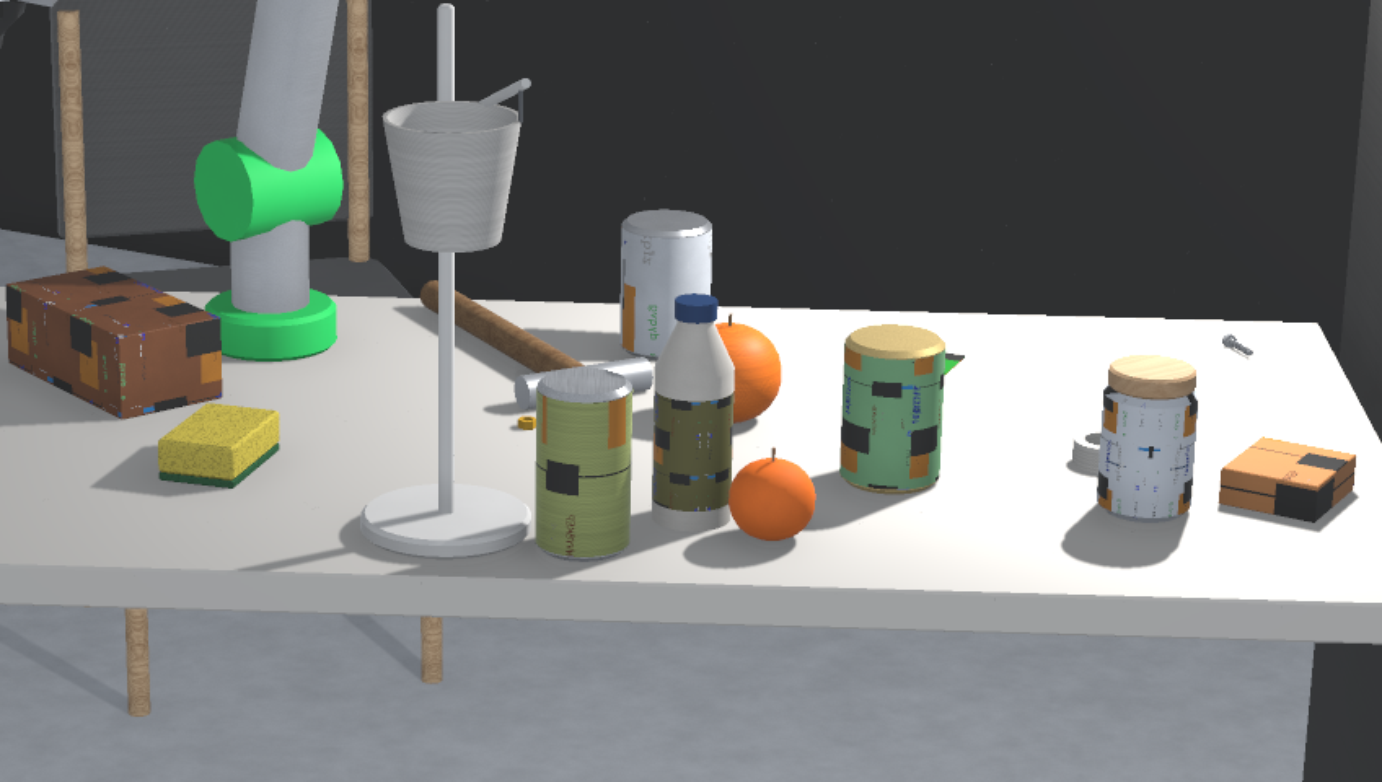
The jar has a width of 7 cm.
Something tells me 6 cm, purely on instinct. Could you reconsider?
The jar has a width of 7 cm.
